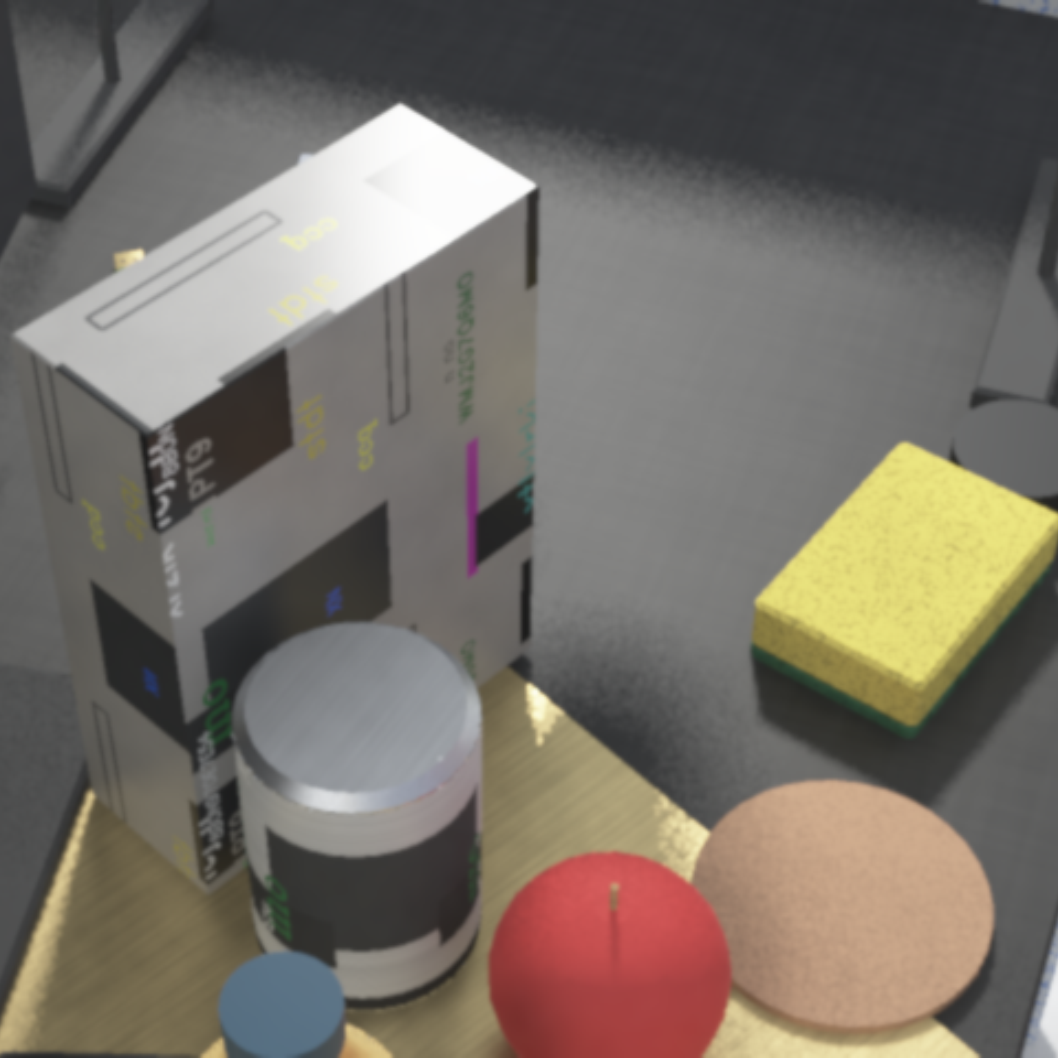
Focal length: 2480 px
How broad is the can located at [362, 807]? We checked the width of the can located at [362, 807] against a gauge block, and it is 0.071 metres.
0.071 metres
